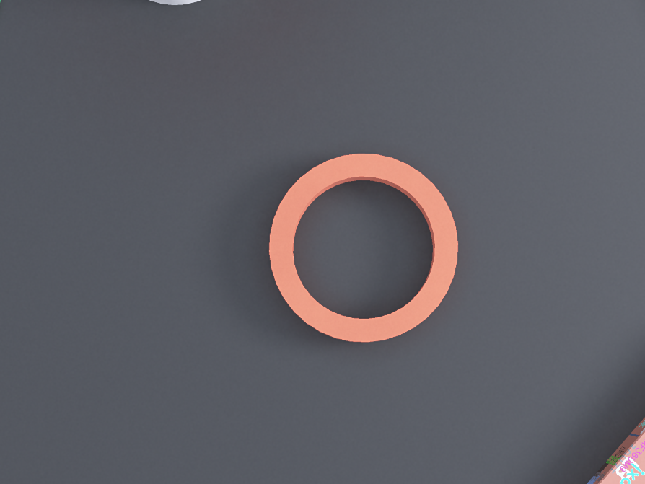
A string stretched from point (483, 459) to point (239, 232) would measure 180 mm.
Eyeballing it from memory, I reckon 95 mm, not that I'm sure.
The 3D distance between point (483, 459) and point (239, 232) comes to 180 mm.
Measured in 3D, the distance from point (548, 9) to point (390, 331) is 198 mm.
